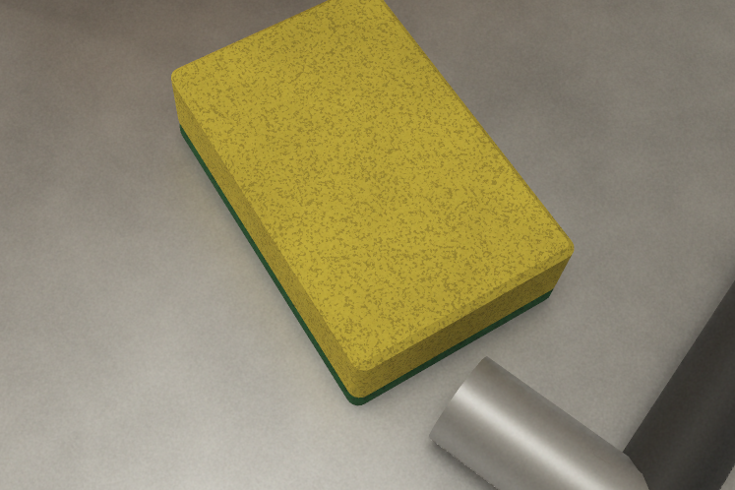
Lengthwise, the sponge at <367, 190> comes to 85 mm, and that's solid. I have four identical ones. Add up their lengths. That would be 340 mm.
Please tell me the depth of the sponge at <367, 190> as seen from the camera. Depth: 223 mm.
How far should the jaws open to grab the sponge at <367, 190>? 57 mm wide.
